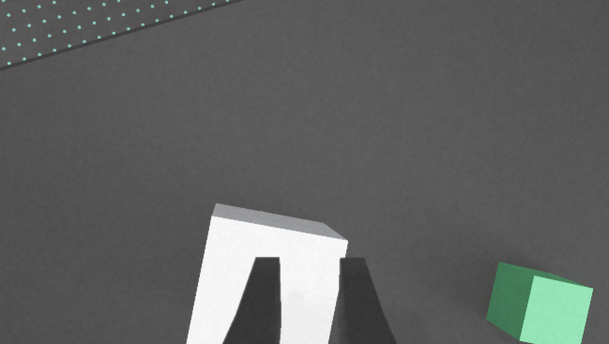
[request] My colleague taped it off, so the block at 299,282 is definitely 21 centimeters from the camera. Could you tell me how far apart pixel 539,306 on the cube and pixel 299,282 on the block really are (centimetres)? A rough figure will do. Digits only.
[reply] 13
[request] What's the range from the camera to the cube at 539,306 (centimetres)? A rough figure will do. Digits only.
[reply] 25
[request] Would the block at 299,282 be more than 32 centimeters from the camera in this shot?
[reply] no
